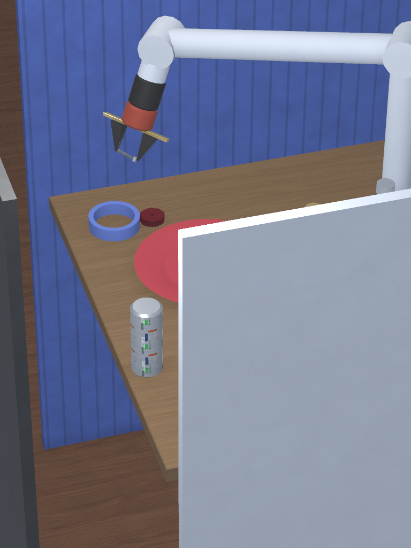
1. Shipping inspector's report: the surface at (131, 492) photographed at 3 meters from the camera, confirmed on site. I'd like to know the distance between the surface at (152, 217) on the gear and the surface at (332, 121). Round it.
about 0.4 meters
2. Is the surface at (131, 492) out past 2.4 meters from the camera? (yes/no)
yes
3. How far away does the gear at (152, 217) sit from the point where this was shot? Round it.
about 2.6 meters
